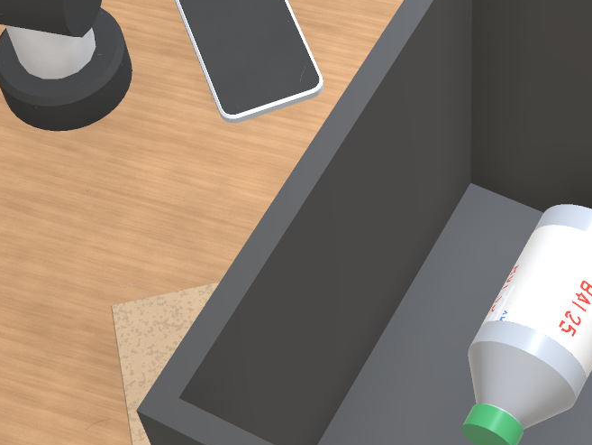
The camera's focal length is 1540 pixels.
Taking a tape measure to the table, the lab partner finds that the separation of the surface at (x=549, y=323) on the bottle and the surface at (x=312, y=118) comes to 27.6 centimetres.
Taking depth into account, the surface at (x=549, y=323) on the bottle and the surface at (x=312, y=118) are 27.6 centimetres apart.
